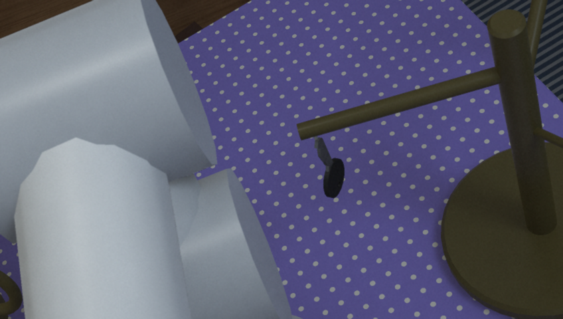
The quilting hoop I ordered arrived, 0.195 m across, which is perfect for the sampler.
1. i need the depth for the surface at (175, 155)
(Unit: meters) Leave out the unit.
0.518
